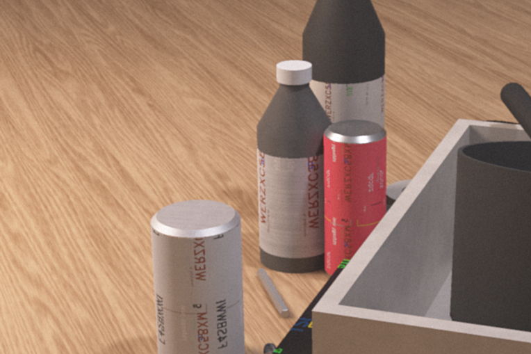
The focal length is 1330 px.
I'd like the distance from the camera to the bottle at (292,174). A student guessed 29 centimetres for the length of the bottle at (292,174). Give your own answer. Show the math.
Real span: about 18.6 cm
Edge pixels: (286, 273), (298, 61)
Span in pixels = sqrt((298 - 286)^2 + (273 - 61)^2) = 212 px
Distance from the camera = focal length * real span / span in pixels = 1330 * 18.6 / 212 = 116.7 cm
